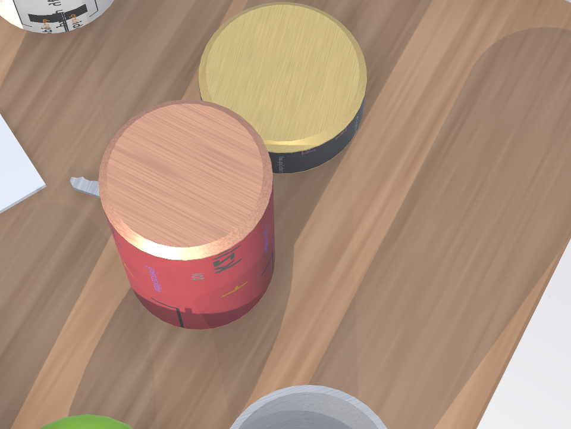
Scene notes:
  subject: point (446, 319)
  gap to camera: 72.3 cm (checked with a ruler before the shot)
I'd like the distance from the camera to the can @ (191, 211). 61.1 cm
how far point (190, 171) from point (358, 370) 16.7 cm
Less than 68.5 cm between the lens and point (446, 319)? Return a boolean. false
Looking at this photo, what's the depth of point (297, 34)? 74.4 cm
